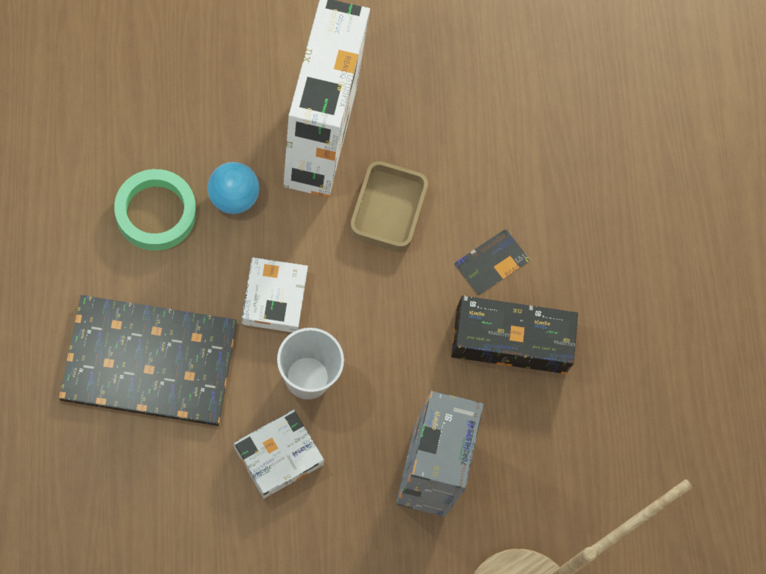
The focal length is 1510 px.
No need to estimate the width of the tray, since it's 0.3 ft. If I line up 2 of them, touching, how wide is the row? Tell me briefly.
It works out to 0.6 ft.
